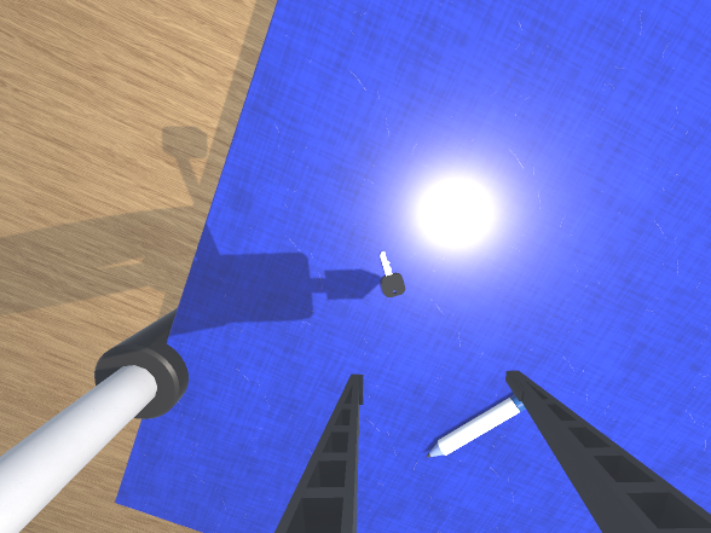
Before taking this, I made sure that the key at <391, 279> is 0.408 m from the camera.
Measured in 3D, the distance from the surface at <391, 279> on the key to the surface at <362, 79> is 0.253 m.
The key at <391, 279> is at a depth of 0.408 m.
